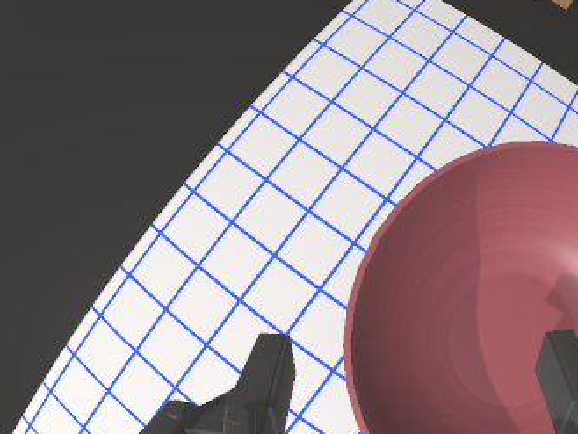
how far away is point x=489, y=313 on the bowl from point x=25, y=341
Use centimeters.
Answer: about 143.2 cm
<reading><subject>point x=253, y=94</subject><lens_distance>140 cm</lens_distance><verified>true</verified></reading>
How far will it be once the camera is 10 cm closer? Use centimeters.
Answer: 130 cm
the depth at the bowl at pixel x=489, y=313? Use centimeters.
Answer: about 23.3 cm
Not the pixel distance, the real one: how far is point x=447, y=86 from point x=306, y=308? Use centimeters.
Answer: about 16.7 cm
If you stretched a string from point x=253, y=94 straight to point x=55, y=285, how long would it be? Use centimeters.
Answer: about 87.7 cm
